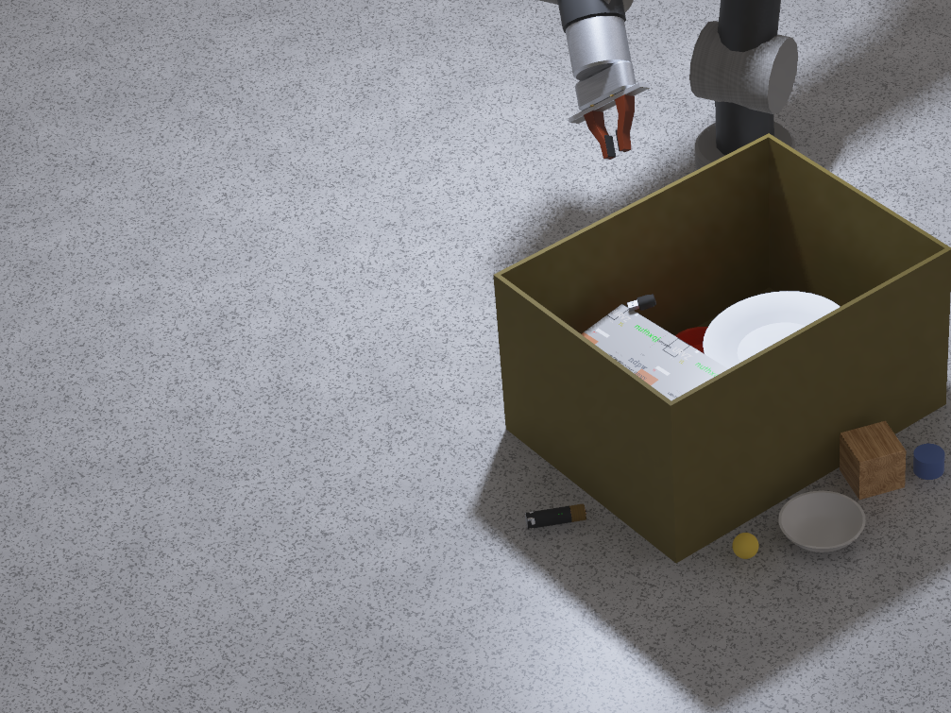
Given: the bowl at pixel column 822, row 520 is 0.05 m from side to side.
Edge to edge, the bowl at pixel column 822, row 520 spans 0.05 m.
